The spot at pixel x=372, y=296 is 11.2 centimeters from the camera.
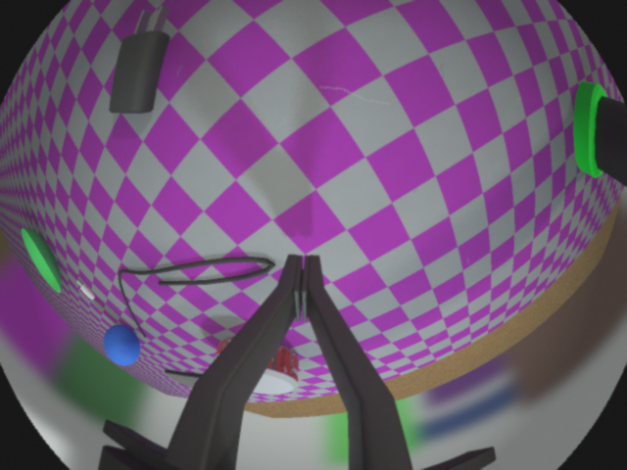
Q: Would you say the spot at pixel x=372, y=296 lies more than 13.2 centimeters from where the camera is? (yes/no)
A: No.
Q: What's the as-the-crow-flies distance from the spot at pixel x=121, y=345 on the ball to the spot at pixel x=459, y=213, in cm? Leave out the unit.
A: 29.5
